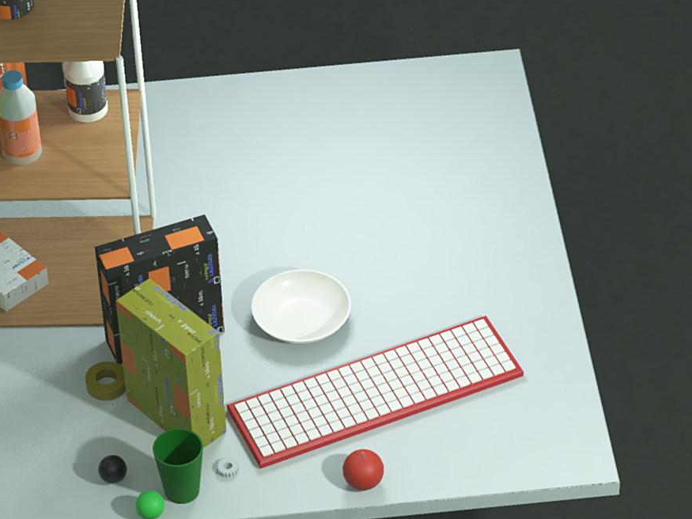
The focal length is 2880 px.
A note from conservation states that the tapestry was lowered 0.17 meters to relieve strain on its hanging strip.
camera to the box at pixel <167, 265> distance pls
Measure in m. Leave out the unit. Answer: 4.3
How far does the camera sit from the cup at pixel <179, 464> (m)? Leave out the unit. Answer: 4.23
